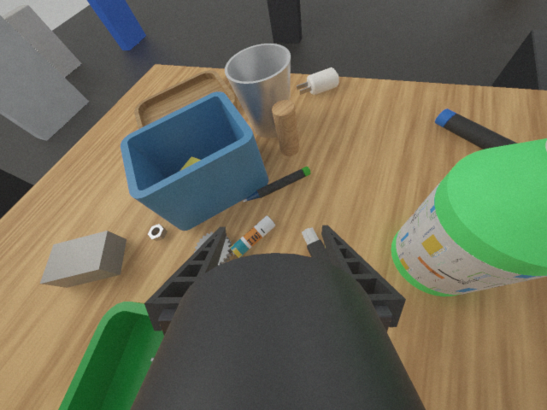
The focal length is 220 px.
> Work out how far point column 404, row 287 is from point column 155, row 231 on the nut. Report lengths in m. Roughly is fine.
0.26 m
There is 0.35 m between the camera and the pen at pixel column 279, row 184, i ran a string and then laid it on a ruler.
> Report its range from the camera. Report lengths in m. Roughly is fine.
0.35 m
